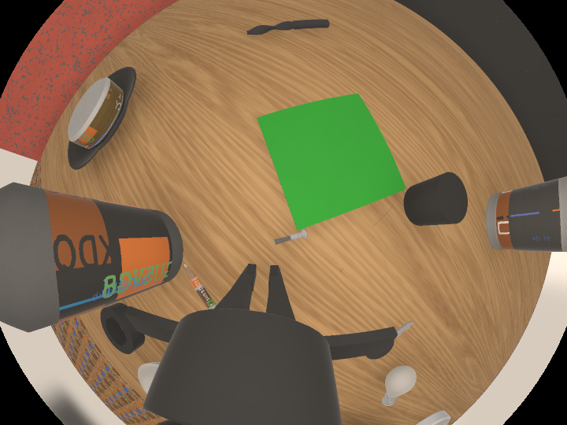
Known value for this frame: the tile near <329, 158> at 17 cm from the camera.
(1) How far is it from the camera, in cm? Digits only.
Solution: 17
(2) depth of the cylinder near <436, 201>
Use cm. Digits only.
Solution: 12
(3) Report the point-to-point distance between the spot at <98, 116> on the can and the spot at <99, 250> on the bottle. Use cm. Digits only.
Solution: 23
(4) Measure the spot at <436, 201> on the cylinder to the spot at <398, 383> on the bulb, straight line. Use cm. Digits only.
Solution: 20
